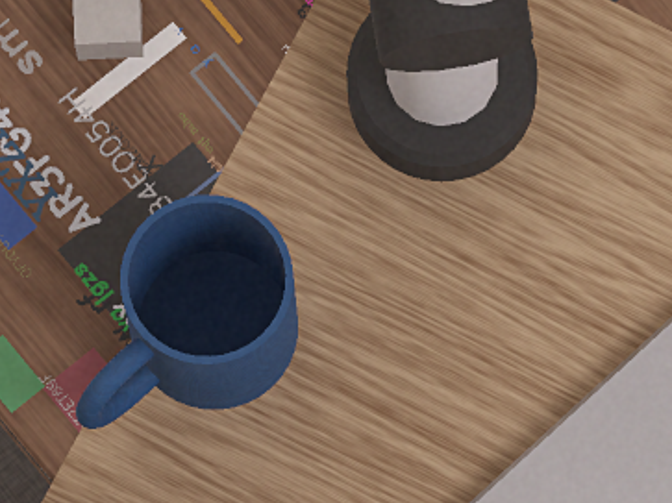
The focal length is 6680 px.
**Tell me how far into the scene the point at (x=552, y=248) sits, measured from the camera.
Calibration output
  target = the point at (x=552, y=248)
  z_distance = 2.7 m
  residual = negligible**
2.7 m

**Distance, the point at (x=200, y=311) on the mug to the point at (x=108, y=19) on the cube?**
0.12 m

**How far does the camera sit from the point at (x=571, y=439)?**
2.67 m

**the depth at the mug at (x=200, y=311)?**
2.69 m

